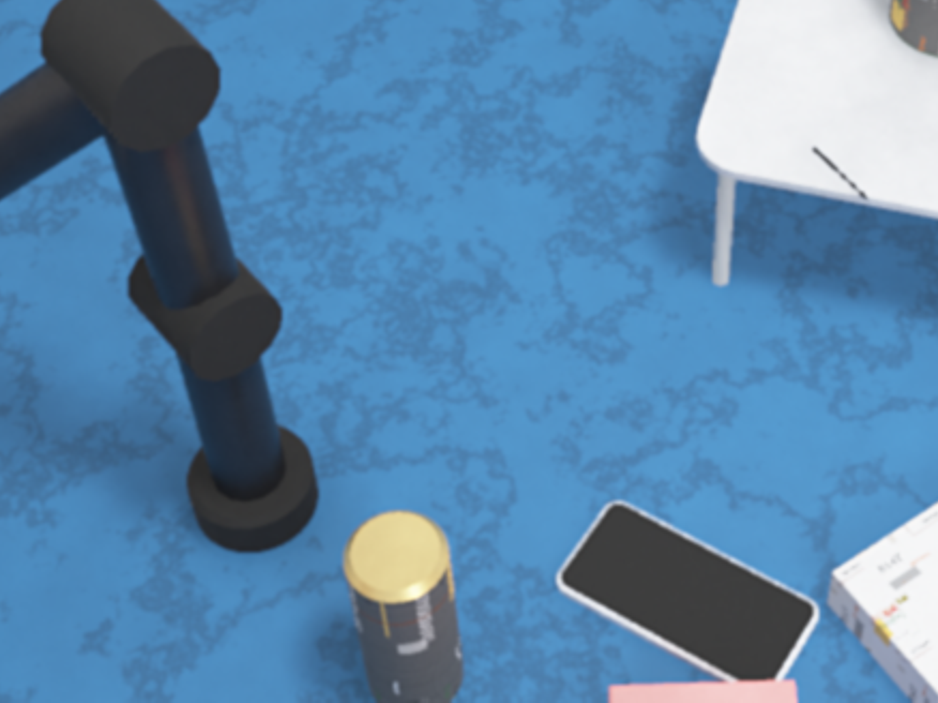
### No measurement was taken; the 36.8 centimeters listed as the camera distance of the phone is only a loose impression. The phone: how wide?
Roughly 6.7 centimeters

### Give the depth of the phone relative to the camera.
Roughly 107.6 centimeters

